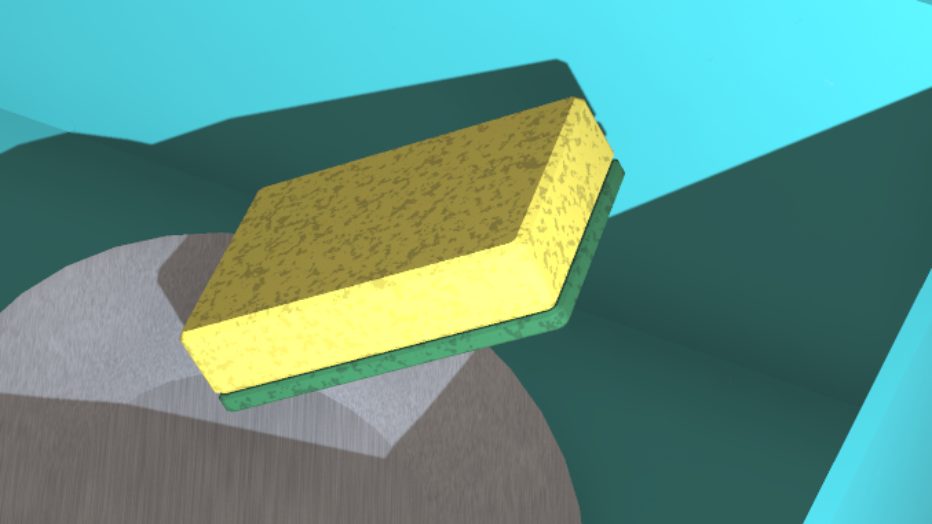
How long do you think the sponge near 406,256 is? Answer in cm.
12.3 centimetres.
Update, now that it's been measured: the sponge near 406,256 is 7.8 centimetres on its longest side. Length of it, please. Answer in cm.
7.8 centimetres.
